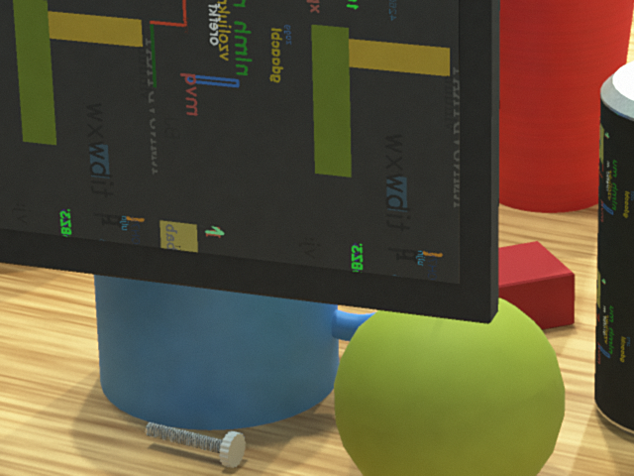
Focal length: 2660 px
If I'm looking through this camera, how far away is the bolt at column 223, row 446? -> 893 millimetres
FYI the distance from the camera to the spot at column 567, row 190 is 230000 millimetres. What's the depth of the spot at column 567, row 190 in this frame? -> About 1089 millimetres, going by the photo. Is 230000 millimetres a typo?
